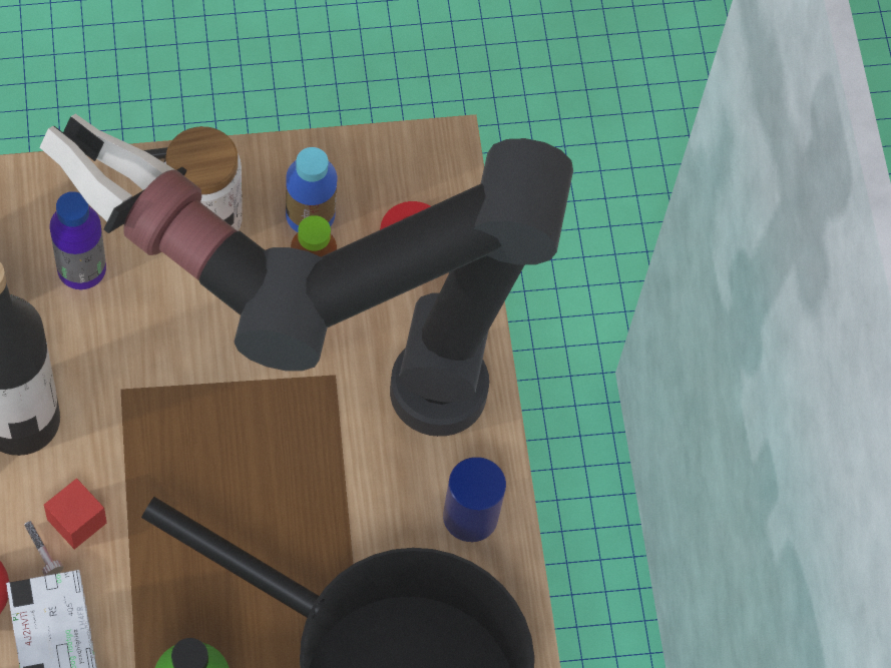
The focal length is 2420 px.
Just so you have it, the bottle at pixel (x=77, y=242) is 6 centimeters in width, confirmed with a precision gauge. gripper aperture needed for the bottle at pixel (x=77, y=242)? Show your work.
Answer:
Physical size ≈ 6.0 cm, as given
No estimate is needed, so the answer is 6.0 cm.
